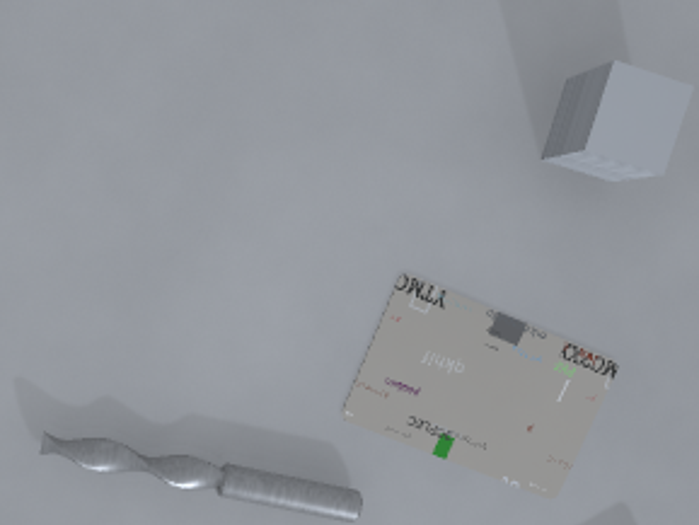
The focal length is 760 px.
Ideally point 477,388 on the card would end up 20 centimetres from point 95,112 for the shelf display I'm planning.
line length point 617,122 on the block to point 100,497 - 20 centimetres
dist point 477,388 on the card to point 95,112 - 15.7 centimetres
